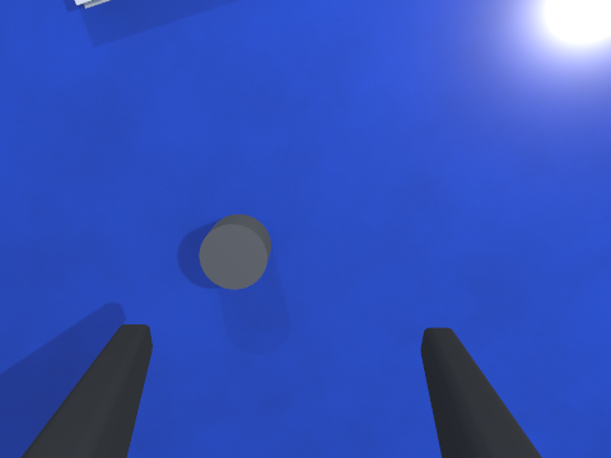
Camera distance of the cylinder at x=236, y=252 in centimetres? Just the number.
25.5

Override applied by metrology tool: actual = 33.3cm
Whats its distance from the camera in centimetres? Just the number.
33.3

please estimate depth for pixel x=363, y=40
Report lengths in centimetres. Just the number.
32.8

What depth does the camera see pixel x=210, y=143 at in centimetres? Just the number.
34.5

